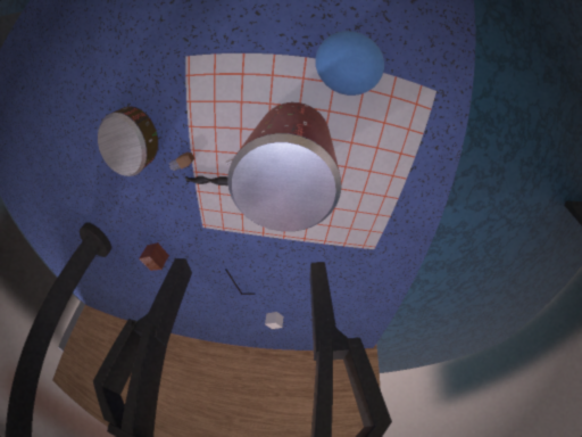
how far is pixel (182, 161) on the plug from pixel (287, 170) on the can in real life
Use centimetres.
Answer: Roughly 16.6 centimetres
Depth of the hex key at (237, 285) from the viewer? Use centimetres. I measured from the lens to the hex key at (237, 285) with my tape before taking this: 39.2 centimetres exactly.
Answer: 39.2 centimetres
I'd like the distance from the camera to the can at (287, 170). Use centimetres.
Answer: Roughly 12.4 centimetres
